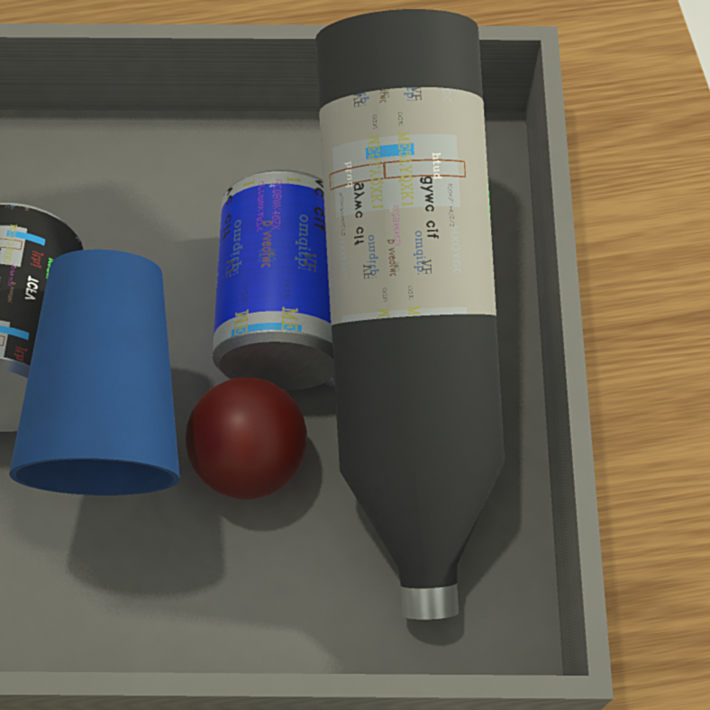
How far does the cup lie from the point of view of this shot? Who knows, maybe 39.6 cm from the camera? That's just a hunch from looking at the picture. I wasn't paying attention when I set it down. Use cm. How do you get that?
True size ~ 6.9 cm
Edge pixels: (29, 372), (170, 372)
Size in the image = 170 - 29 = 141 px
Focal length ~ 1220 px
Depth = focal length * true size / size in the image = 1220 * 6.9 / 141 = 59.7 cm
